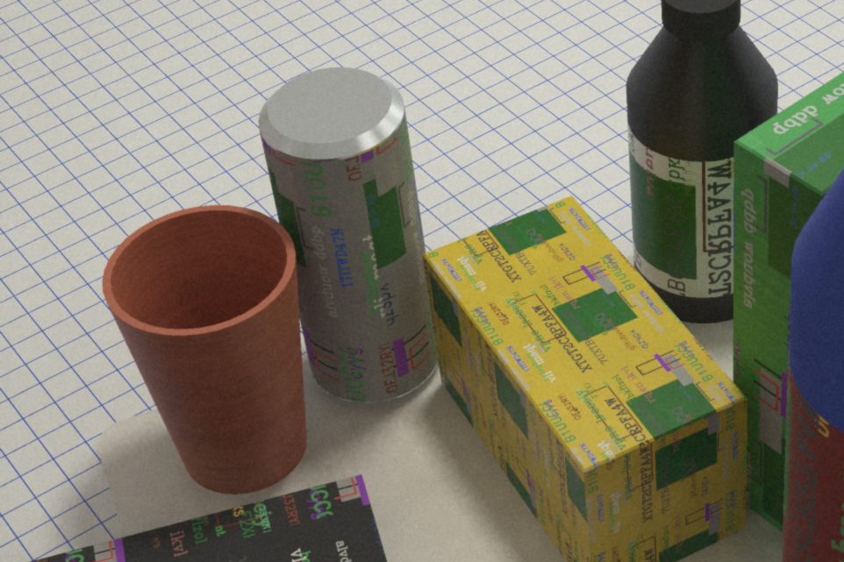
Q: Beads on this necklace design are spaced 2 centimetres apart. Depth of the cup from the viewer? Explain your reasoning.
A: Physical size ≈ 6.1 cm
Opposite edges: (145, 384), (298, 311)
Size in the image = √((298 − 145)² + (384 − 311)²) = 170 px
Focal length ≈ 1860 px
Depth = focal length × physical size / size in the image = 1860 × 6.1 / 170 = 66.7 cm
